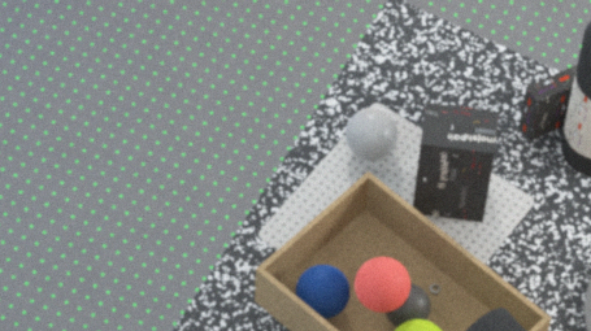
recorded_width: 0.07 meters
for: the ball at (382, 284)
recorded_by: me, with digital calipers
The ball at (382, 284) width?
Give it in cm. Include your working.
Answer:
Actual size ≈ 7.0 cm (as stated)
No estimate is needed, so the answer is 7.0 cm.
